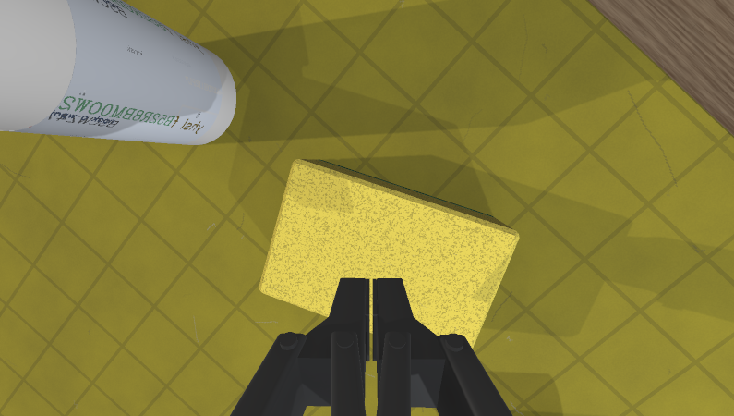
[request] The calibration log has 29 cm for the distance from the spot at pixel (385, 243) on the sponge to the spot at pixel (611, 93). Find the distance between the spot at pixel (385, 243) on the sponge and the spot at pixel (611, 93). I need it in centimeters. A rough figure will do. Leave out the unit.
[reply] 29
